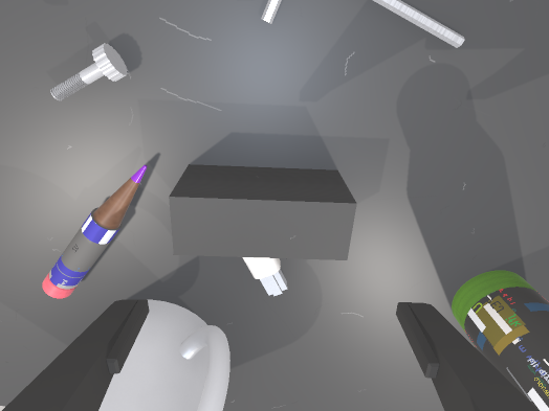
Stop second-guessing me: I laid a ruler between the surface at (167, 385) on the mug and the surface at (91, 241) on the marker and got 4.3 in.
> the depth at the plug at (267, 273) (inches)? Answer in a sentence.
The depth is 9.9 in.
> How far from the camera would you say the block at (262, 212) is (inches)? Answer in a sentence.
The depth is 7.5 in.
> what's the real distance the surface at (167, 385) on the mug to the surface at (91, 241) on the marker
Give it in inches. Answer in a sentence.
That's given as 4.3 in.
